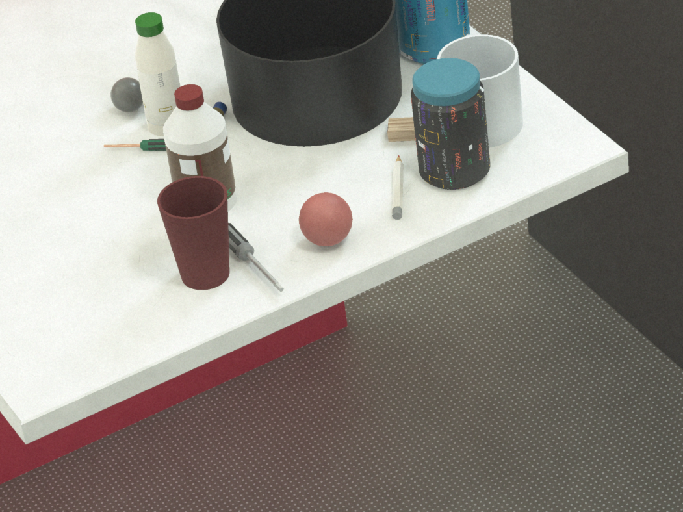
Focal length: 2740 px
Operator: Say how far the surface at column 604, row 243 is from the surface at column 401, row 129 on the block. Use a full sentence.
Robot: A string stretched from the surface at column 401, row 129 on the block to the surface at column 604, row 243 would measure 0.95m.
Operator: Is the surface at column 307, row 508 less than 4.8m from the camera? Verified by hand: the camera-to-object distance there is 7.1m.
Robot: No
